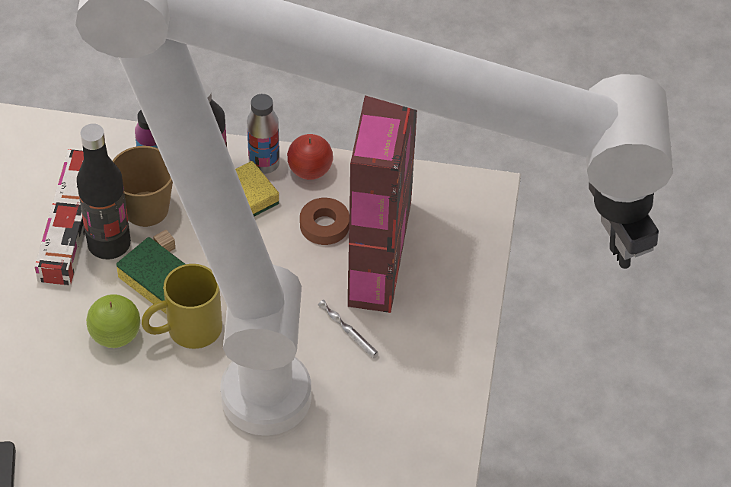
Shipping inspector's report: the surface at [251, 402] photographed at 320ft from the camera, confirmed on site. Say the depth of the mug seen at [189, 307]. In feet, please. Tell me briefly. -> That's 7.6ft.
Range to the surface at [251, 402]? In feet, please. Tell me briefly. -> I think there's been a mix-up: it looks like 7.5ft, not 320ft.
